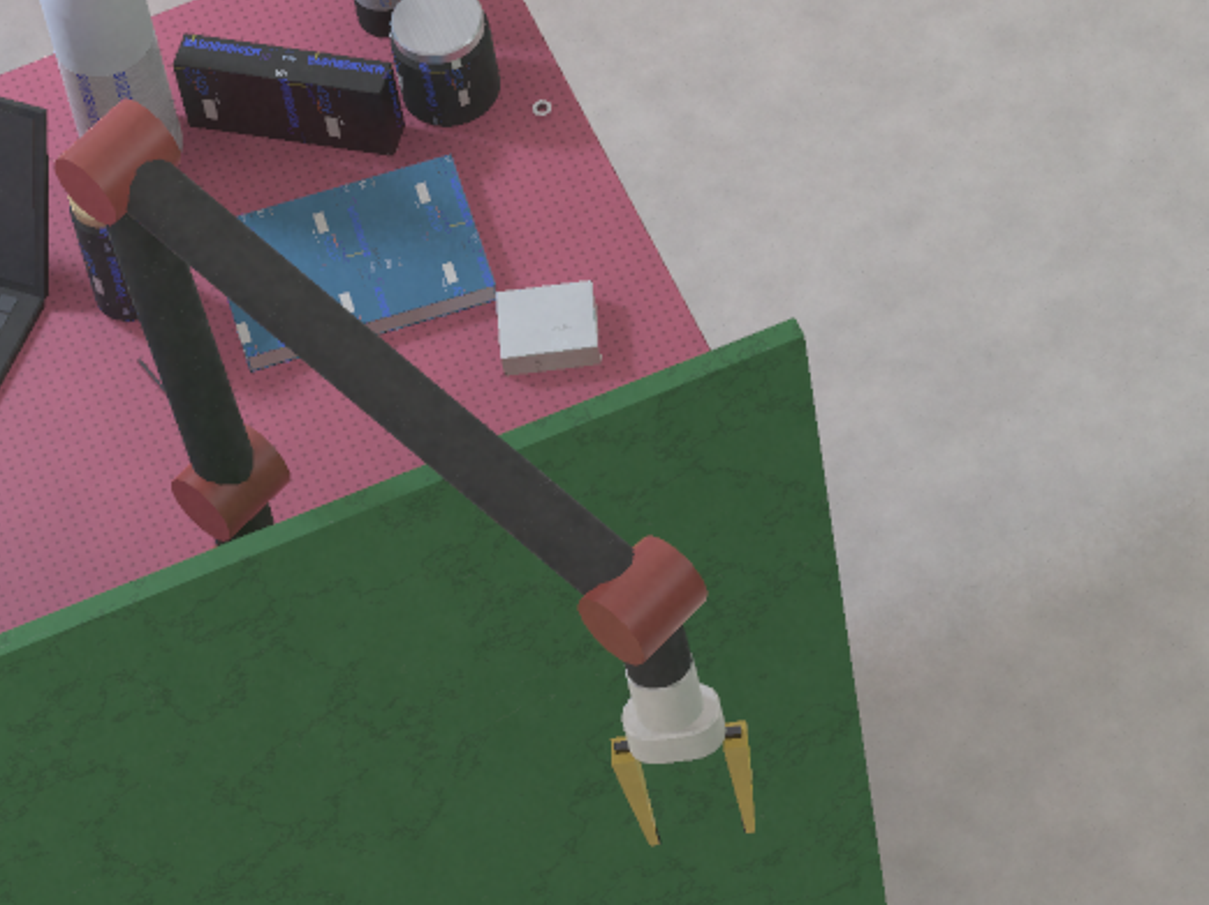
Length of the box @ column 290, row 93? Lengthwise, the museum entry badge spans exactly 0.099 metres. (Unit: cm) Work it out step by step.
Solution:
Distance: about 551.9 cm
Edges: (176, 78), (401, 110)
Size in the image = sqrt((401 - 176)^2 + (110 - 78)^2) = 227 px
Focal length: about 6330 px
Physical size = distance * size in the image / focal length = 551.9 * 227 / 6330 = 19.8 cm
